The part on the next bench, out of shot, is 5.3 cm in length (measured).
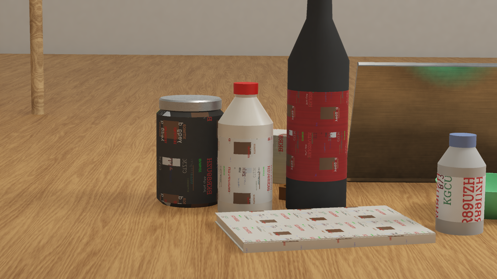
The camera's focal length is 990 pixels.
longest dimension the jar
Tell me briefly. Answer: The longest visible dimension of the jar is 14.2 cm.
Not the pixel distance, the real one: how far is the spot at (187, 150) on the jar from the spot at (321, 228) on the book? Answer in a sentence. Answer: From the spot at (187, 150) on the jar to the spot at (321, 228) on the book it is 22.4 cm.
